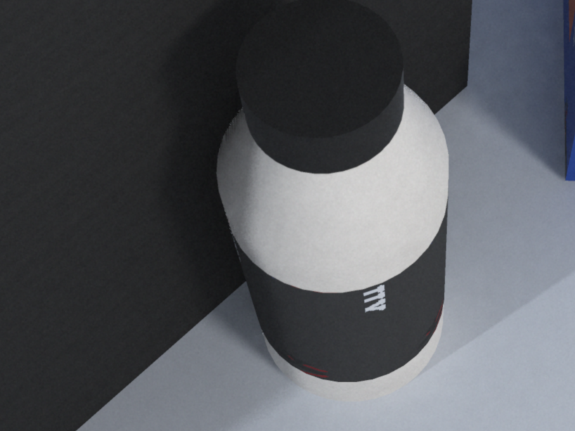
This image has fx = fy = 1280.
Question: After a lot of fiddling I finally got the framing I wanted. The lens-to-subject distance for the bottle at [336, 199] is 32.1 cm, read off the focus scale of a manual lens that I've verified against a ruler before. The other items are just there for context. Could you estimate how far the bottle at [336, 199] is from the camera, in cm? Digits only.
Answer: 32.1

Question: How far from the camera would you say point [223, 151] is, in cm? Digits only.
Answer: 34.8

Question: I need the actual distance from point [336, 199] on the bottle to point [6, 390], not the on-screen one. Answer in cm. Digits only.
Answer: 12.7

